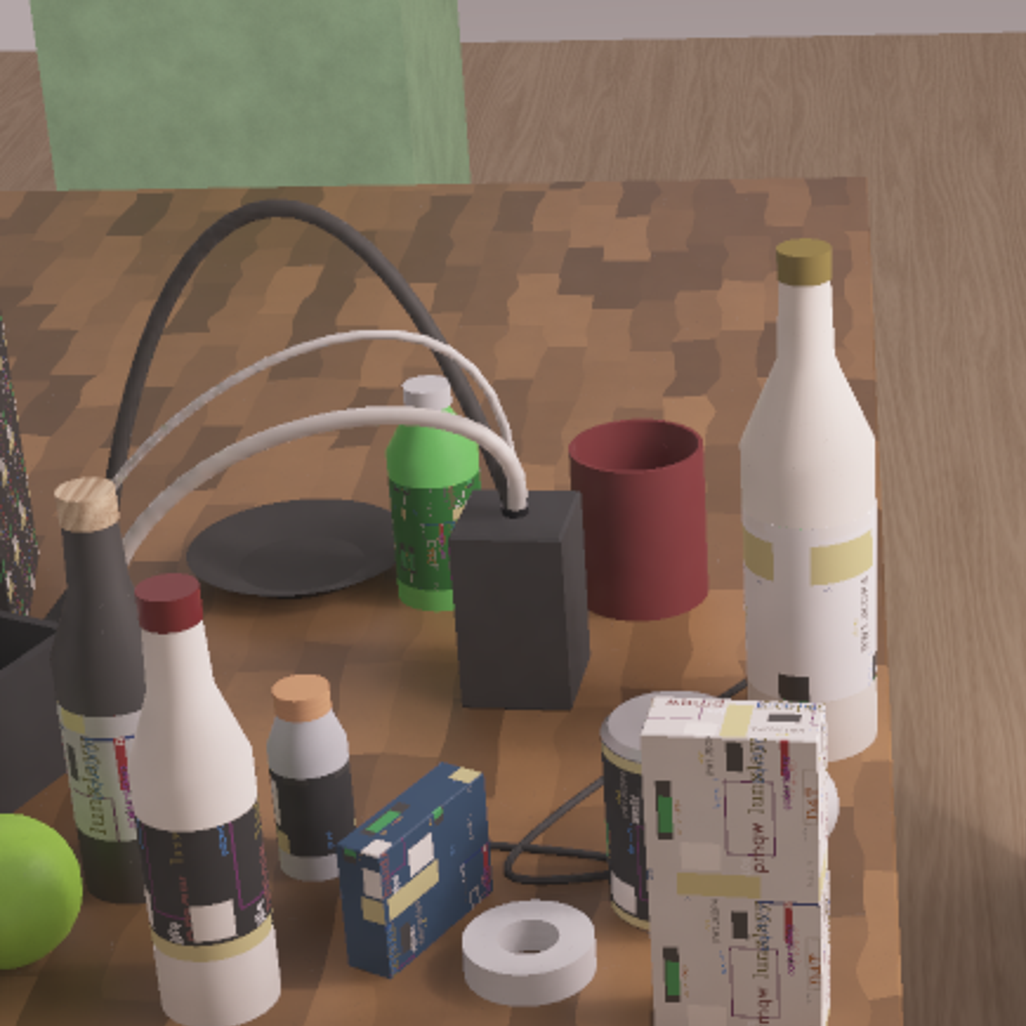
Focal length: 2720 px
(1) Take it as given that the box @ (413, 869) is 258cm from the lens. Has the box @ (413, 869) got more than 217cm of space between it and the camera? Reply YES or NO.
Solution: YES
